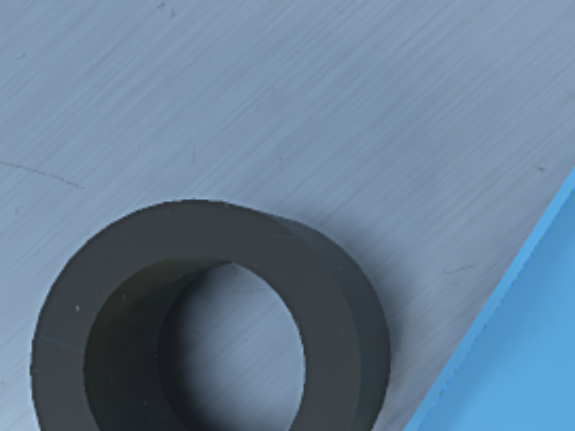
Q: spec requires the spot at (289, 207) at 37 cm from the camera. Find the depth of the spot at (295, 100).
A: 31.4 cm, roughly.
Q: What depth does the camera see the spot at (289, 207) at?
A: I'd estimate 31.1 cm.
